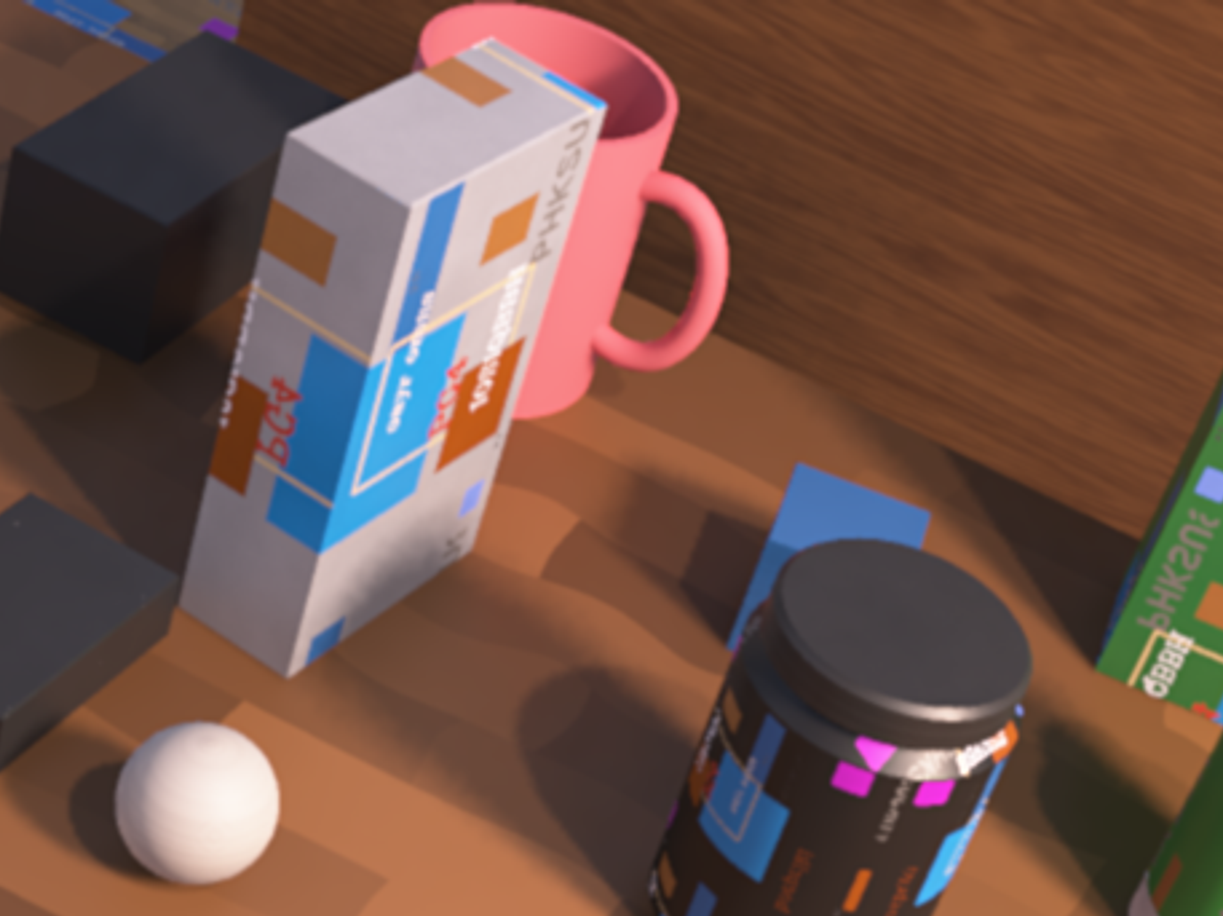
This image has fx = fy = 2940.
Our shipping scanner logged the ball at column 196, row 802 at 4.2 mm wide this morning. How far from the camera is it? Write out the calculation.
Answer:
4.2 mm can't be right, so I'll go by the picture.
Actual span ≈ 4.2 cm
Opposite edges: (116, 803), (276, 803)
Apparent span = 276 - 116 = 160 px
Distance = focal length · actual span / apparent span = 2940 · 4.2 / 160 = 77.2 cm
